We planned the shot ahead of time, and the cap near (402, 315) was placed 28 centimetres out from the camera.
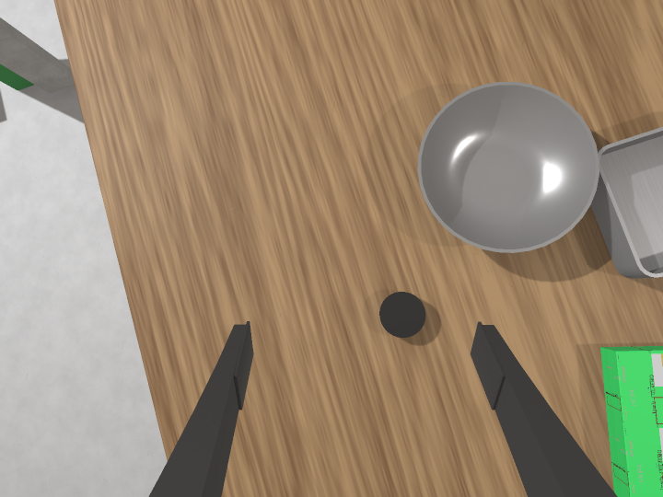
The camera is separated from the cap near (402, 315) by 28 centimetres.
